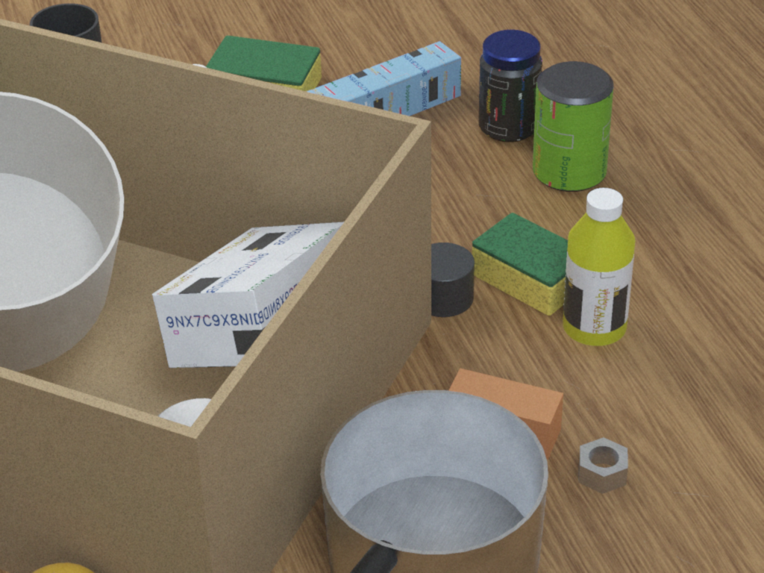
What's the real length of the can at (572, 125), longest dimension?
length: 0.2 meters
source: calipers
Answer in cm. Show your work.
Real size = 20.0 cm, as given
There's nothing to calculate: the length is 20.0 cm.
